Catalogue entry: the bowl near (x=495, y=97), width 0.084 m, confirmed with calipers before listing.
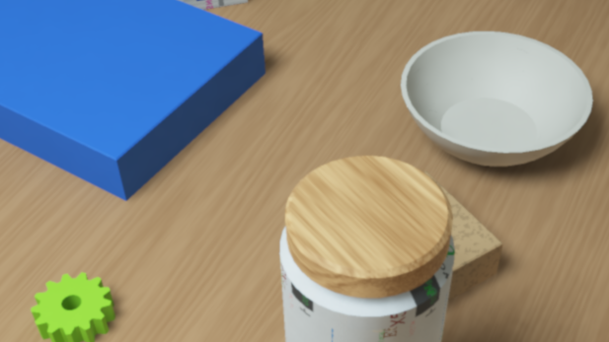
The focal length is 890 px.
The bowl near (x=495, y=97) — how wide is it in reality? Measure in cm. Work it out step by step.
True size ≈ 8.4 cm (your figure)
So the width is 8.4 cm.
